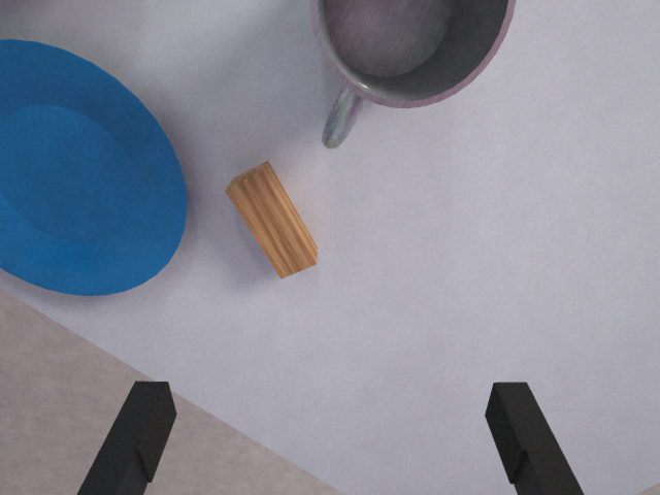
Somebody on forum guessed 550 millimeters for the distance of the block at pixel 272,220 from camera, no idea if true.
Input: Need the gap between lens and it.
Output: The camera is 298 millimeters from the block at pixel 272,220.
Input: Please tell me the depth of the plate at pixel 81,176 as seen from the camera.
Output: Roughly 310 millimeters from the viewpoint.
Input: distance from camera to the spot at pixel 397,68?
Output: 271 millimeters, roughly.
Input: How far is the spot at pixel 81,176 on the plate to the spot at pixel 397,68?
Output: I get 234 millimeters.
